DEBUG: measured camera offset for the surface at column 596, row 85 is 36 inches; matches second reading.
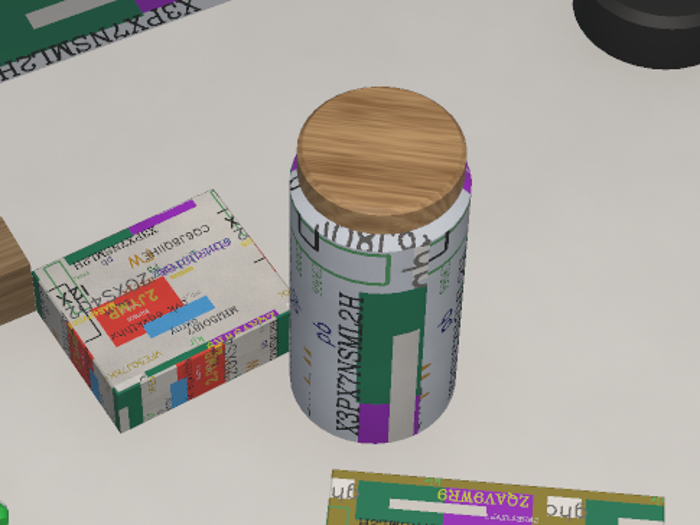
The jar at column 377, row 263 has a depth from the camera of 29.2 inches.
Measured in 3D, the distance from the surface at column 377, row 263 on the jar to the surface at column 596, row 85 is 7.9 inches.
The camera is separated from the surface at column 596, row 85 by 36 inches.
